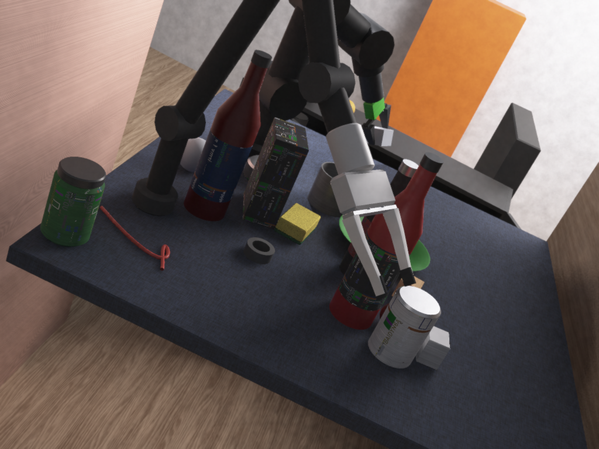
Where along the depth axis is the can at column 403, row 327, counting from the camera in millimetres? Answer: ~1071 mm.
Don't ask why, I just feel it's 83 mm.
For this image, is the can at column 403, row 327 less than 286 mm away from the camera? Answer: Nope.
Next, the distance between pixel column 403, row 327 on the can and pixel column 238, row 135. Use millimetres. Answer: ~406 mm.
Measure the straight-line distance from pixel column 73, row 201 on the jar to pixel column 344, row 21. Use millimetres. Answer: ~712 mm.
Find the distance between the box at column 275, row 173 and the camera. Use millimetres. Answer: ~1272 mm.
